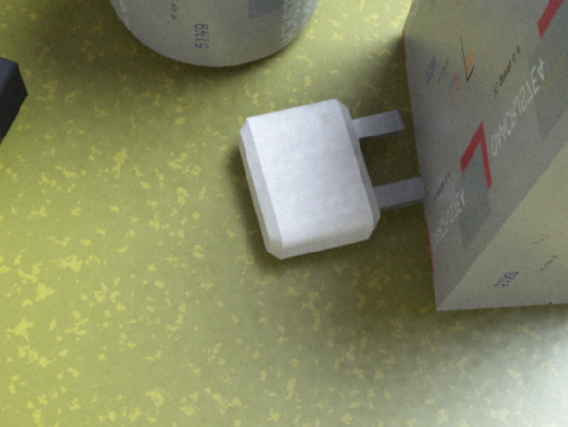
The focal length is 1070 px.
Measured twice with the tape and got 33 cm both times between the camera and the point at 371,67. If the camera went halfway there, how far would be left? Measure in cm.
16.5 cm
